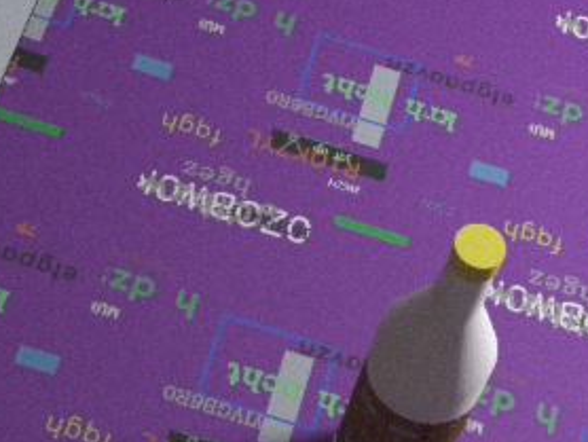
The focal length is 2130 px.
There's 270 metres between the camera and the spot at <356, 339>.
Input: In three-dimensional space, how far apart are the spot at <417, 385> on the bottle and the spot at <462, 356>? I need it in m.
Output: 0.03 metres.
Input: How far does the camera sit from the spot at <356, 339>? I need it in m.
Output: About 1.53 metres, going by the photo. Is 270 metres a typo?
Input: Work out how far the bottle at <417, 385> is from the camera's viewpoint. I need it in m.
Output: 1.3 metres.
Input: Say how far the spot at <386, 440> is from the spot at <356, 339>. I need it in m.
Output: 0.18 metres.
